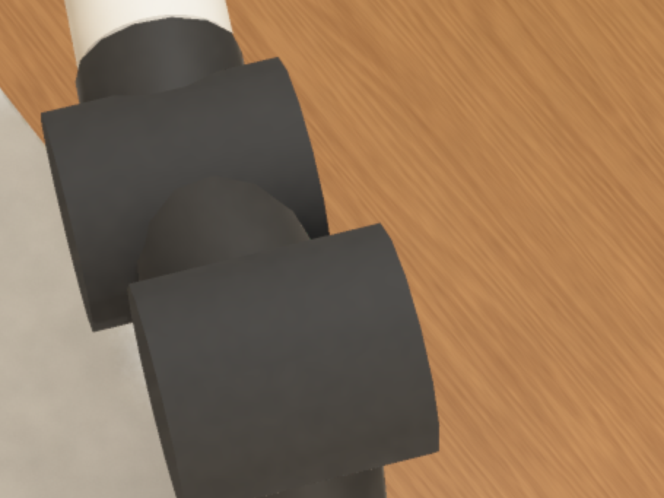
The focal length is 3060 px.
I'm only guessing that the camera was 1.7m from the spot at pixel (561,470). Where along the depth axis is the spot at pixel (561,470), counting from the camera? 2.49m
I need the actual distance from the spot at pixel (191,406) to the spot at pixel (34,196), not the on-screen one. 0.45m
